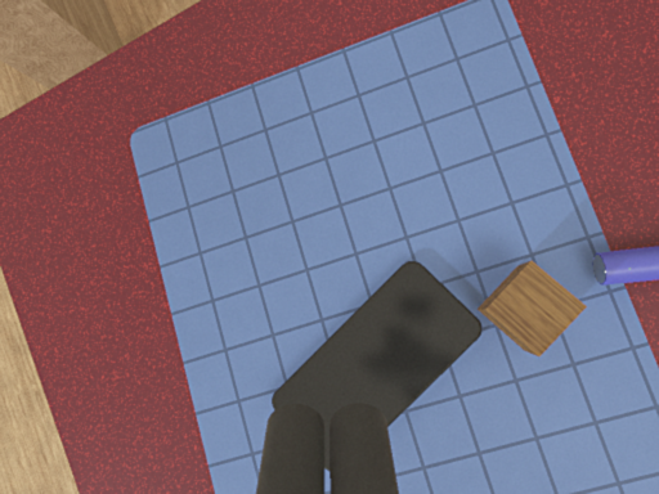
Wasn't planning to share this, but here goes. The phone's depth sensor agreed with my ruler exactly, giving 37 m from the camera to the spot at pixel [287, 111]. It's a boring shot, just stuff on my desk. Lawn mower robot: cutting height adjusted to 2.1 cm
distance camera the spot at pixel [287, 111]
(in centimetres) 37 m can't be right. It looks like about 37.3 cm.
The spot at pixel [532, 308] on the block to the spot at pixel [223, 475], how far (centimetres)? 24.4 cm
